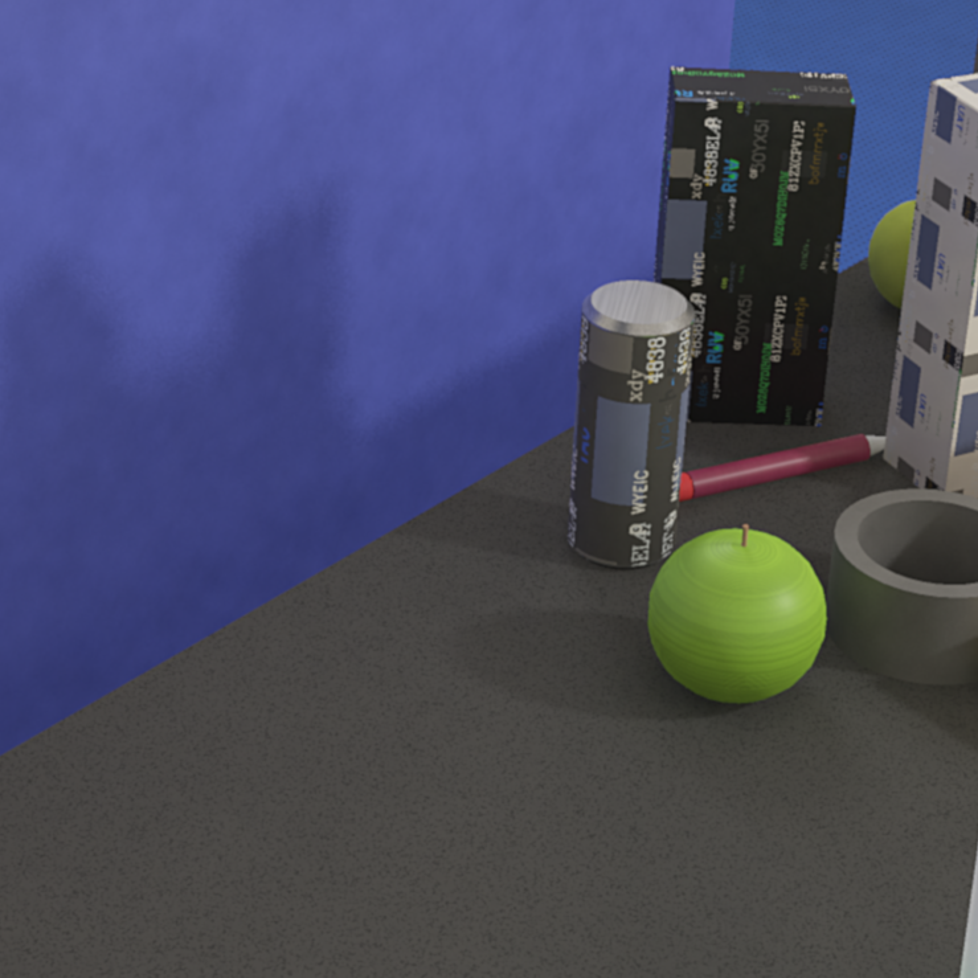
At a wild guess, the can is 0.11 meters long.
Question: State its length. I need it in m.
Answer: 0.14 meters

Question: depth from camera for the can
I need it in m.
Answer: 1.33 meters

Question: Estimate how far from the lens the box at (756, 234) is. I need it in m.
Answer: 1.46 meters

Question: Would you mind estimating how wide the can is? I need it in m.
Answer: 0.05 meters

